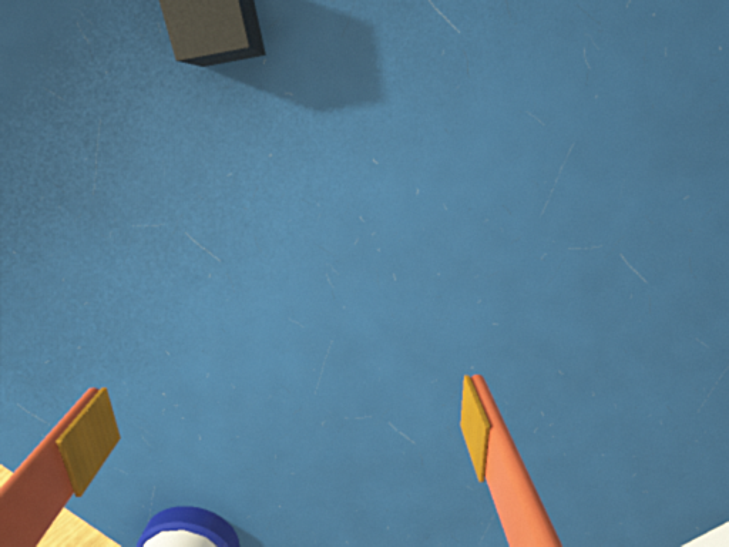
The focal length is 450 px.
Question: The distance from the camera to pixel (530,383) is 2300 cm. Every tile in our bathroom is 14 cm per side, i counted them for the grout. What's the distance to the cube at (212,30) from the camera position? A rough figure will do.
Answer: 24 cm.

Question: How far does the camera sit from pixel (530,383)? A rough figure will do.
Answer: Roughly 36 cm. The 2300 cm figure must have the wrong number or unit.

